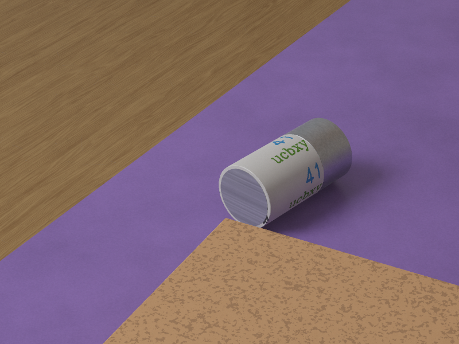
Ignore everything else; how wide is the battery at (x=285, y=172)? 2.5 centimeters
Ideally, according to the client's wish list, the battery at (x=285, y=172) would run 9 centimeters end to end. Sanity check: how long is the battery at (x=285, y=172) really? 5.5 centimeters
